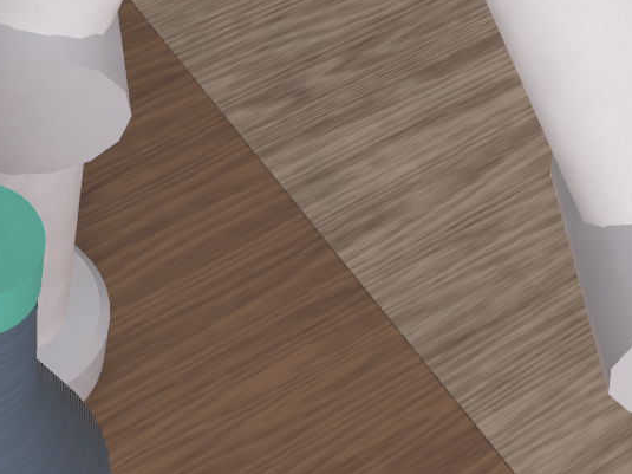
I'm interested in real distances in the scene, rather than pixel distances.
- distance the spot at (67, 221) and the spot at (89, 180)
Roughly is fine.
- 14 cm
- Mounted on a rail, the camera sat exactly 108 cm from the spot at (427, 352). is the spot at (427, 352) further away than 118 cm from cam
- nope
